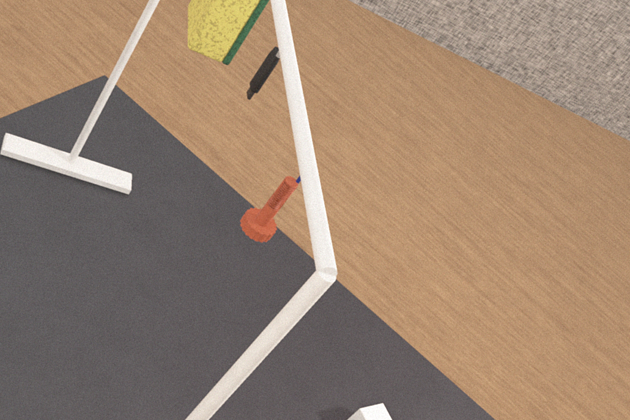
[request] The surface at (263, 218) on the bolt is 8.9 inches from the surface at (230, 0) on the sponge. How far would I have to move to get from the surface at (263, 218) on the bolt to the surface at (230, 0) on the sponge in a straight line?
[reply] 8.9 inches
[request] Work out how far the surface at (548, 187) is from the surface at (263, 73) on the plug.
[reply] roughly 100 inches
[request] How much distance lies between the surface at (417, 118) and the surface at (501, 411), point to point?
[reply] roughly 42.7 inches
